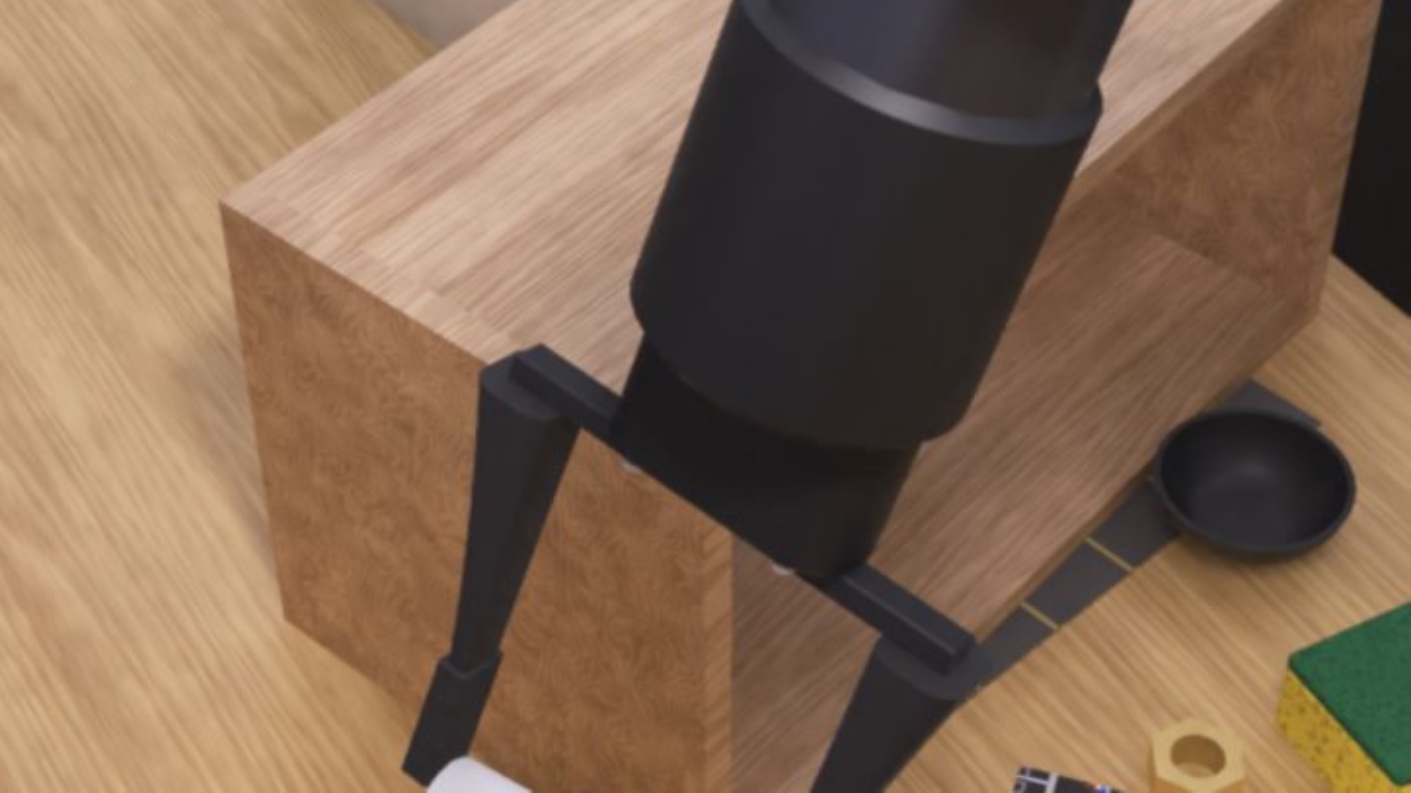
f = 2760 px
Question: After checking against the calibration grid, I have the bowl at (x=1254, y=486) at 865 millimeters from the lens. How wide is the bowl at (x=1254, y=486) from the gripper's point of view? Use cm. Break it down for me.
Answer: Distance from the camera = 86.5 cm (your figure)
Edge pixels: (1156, 486), (1355, 486)
Apparent span = 1355 − 1156 = 199 px
Physical span = distance from the camera × apparent span / focal length = 86.5 × 199 / 2760 = 6.2 cm
